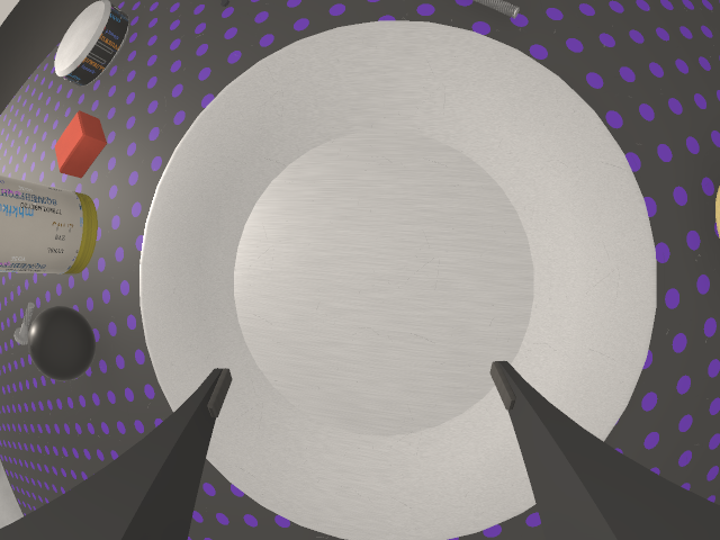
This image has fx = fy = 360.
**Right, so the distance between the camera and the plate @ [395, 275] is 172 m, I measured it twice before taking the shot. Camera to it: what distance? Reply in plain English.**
It looks closer to 172 mm, so I'd double-check that 172 m.

